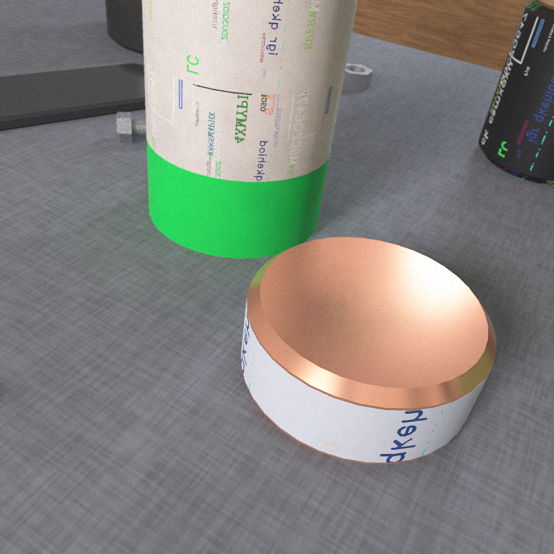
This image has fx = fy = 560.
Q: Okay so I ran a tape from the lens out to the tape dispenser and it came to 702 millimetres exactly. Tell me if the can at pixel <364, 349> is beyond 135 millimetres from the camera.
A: yes
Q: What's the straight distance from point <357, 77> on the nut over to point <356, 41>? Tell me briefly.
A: Approximately 157 millimetres.
